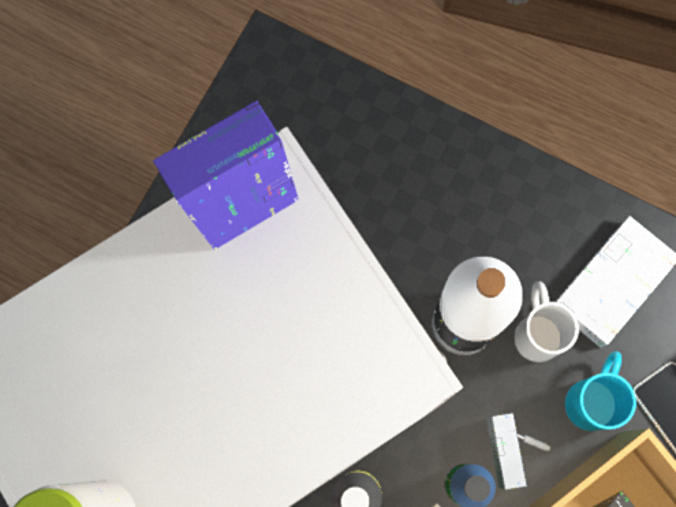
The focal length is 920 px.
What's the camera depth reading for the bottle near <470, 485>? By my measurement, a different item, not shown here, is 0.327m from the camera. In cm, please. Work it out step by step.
Actual size ≈ 5.3 cm
Endpoints: (460, 505), (479, 466)
Size in pixels = √((479 − 460)² + (505 − 466)²) = 43 px
Depth = focal length × actual size ÷ size in pixels = 920 × 5.3 ÷ 43 = 113.4 cm
